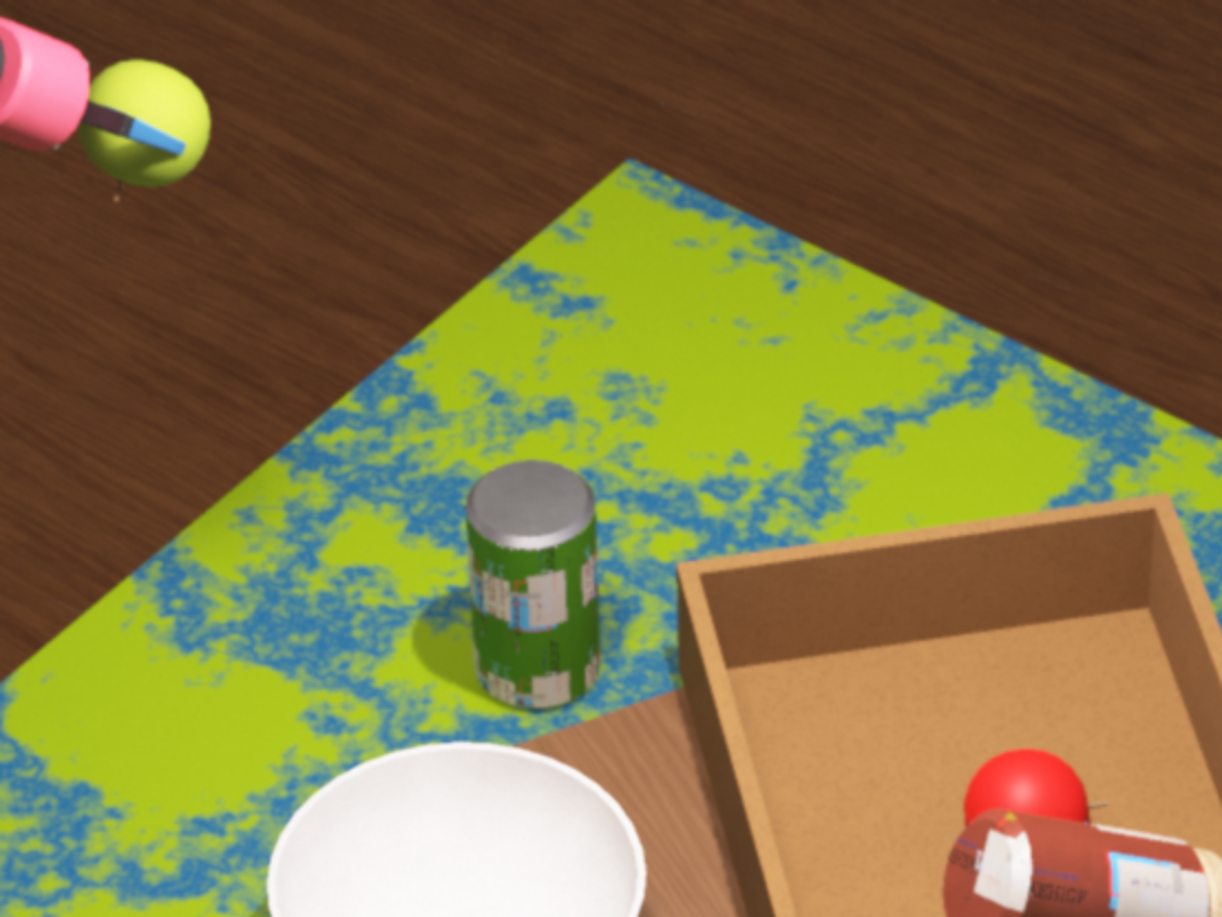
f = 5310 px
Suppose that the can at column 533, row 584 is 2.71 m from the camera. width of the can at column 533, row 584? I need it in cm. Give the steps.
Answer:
Distance = 271.0 cm (given)
Edge pixels: (471, 586), (597, 582)
Size in the image = √((597 − 471)² + (586 − 582)²) = 126 px
Real size = distance × size in the image ÷ focal length = 271.0 × 126 ÷ 5310 = 6.4 cm
